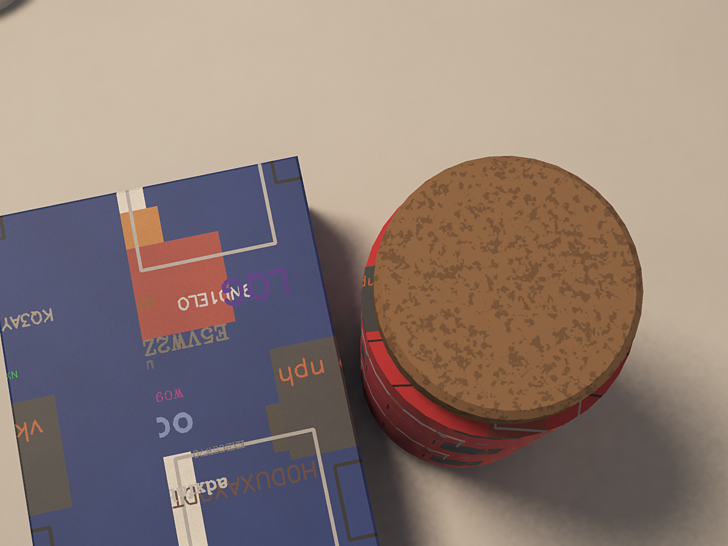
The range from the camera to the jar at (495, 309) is 293 mm.
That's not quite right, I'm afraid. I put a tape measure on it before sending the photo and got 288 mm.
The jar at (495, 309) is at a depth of 288 mm.
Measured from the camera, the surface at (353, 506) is 367 mm away.
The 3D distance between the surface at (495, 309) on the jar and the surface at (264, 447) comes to 111 mm.
